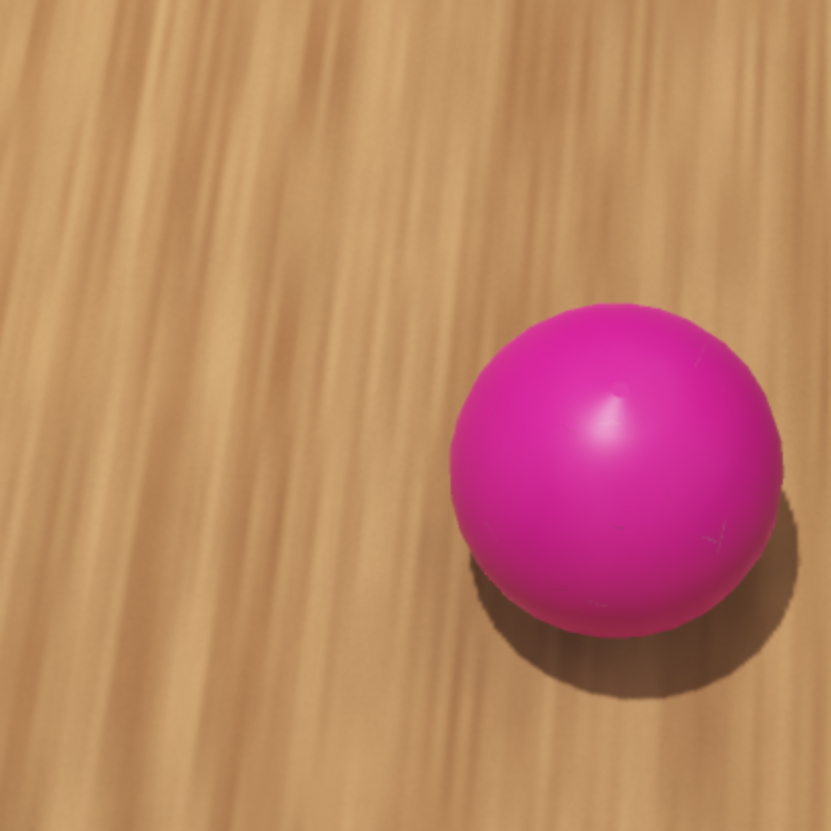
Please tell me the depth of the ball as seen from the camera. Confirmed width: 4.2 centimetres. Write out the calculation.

Physical span ≈ 4.2 cm (given)
Edges: (498, 352), (733, 587)
Apparent span = √((733 - 498)² + (587 - 352)²) = 332 px
Focal length ≈ 2670 px
Depth = focal length · physical span / apparent span = 2670 · 4.2 / 332 = 33.8 cm
